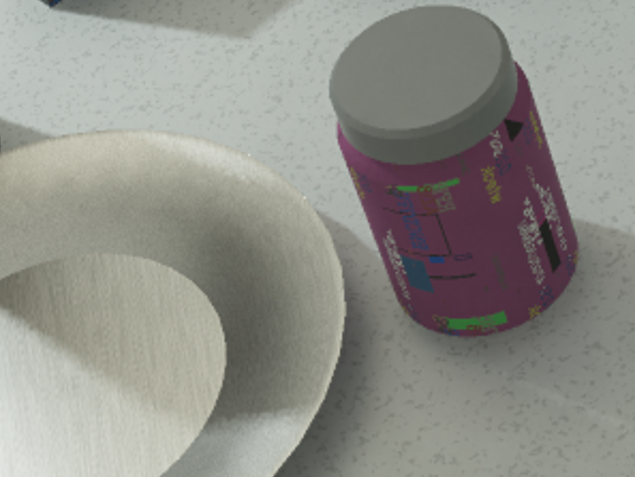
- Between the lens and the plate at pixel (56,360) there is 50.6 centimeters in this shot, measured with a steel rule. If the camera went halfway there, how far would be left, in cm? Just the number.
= 25.3
